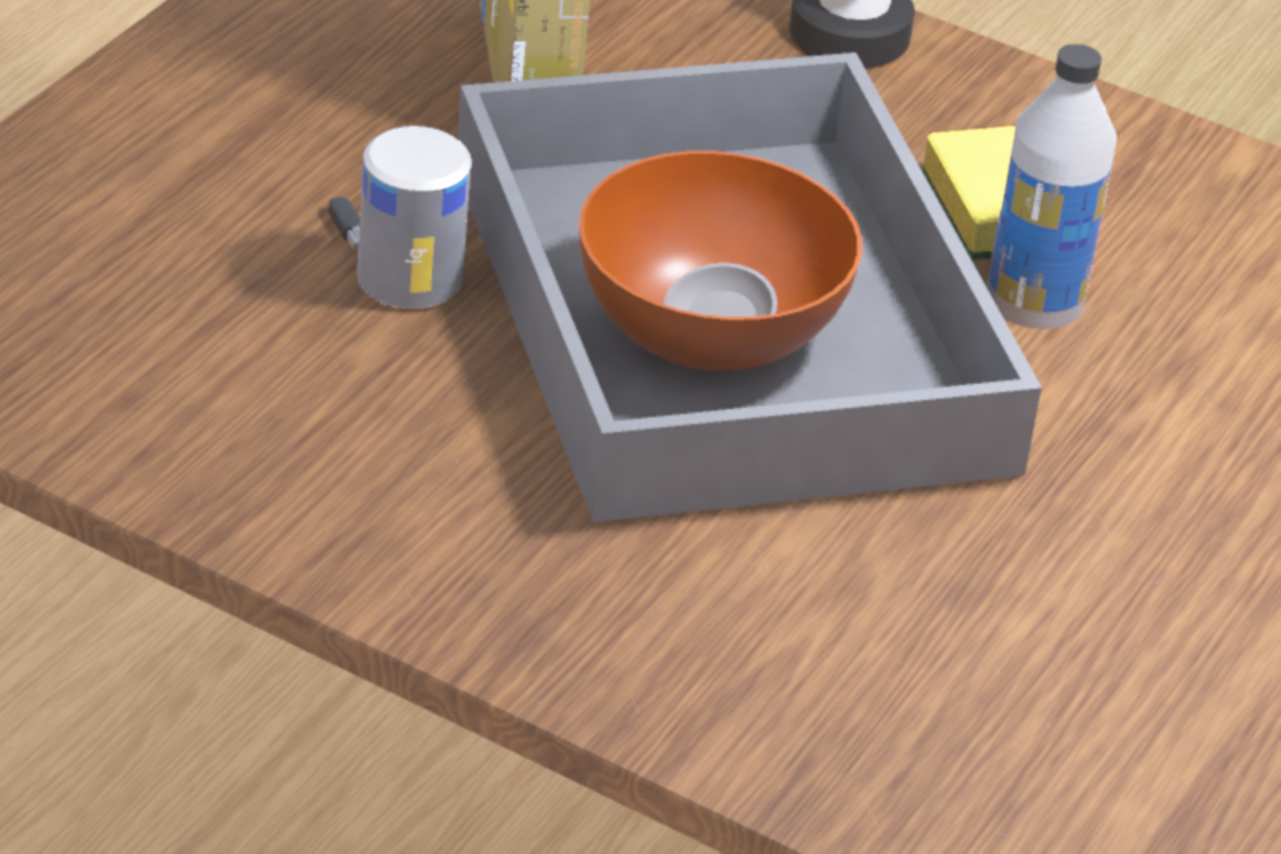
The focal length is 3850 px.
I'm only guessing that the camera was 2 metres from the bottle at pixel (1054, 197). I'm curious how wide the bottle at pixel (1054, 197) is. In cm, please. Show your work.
Depth ≈ 265.8 cm
Edges: (1007, 176), (1104, 195)
Apparent size = √((1104 - 1007)² + (195 - 176)²) = 99 px
Physical size = depth · apparent size / focal length = 265.8 · 99 / 3850 = 6.8 cm
